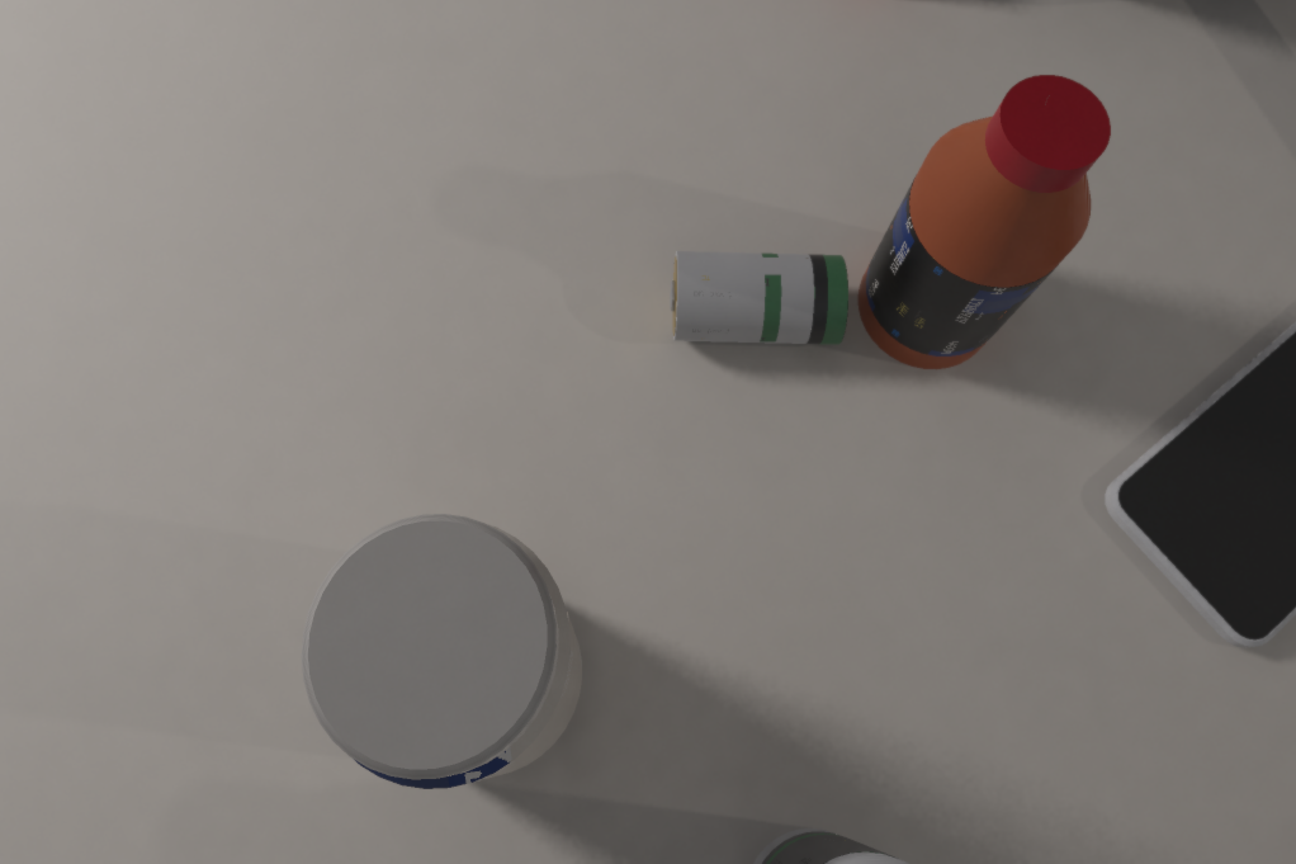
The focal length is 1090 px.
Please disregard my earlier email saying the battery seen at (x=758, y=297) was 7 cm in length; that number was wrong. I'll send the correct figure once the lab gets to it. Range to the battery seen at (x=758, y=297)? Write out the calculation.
Real span ≈ 6.2 cm
Edge pixels: (671, 295), (847, 300)
Span in pixels = √((847 − 671)² + (300 − 295)²) = 176 px
Depth = focal length × real span / span in pixels = 1090 × 6.2 / 176 = 38.4 cm
